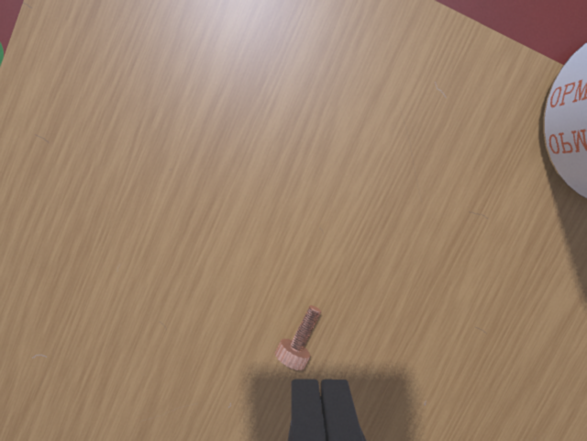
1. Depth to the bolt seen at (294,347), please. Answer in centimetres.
The bolt seen at (294,347) sits about 16.2 cm away.
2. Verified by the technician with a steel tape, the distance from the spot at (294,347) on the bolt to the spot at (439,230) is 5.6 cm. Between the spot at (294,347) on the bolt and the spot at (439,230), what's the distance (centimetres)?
5.6 cm
